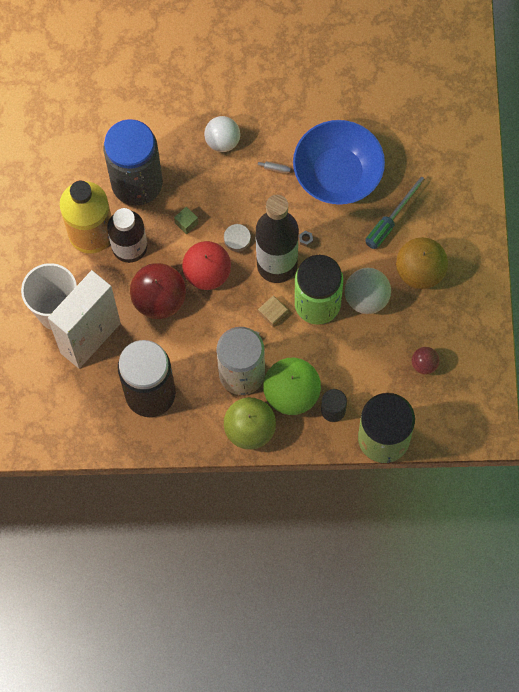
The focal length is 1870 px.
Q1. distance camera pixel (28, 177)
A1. 9.1 feet or so.

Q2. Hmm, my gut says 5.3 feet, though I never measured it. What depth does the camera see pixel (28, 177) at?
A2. Roughly 9.1 feet from the viewpoint.

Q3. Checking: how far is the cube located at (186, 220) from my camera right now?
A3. About 9 feet from the camera.

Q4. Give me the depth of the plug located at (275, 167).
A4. 9.1 feet, roughly.

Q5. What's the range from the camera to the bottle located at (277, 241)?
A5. 8.5 feet or so.

